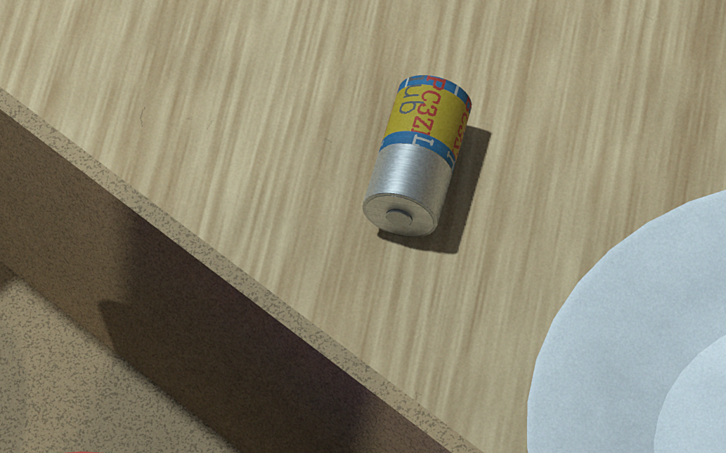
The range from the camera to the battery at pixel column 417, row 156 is 100.9 cm.
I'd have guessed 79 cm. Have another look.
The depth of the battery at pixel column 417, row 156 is 100.9 cm.
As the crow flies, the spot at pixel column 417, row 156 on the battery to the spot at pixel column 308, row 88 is 6.8 cm.
